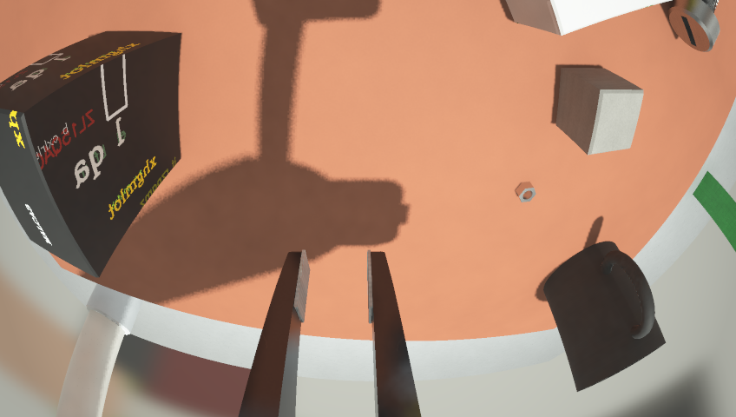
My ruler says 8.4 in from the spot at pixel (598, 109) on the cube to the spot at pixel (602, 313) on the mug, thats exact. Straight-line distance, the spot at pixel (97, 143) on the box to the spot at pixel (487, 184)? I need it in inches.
8.8 in.
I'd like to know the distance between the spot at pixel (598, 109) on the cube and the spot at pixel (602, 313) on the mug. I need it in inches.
8.4 in.
